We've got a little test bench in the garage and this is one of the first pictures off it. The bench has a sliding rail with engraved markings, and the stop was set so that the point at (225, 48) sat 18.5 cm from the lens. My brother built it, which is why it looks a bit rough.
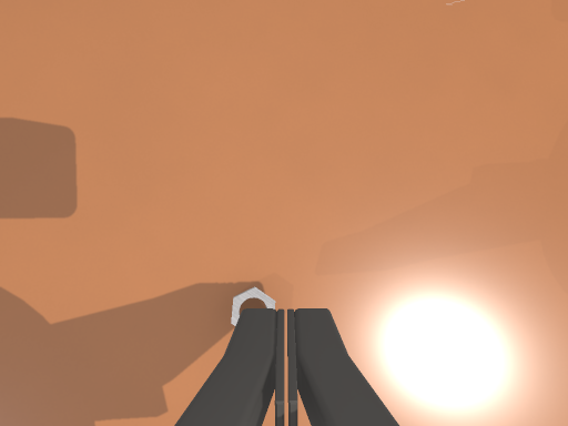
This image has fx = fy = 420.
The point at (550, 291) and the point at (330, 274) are 9.8 cm apart.
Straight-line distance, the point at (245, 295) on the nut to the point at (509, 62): 16.2 cm.
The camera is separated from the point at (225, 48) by 18.5 cm.
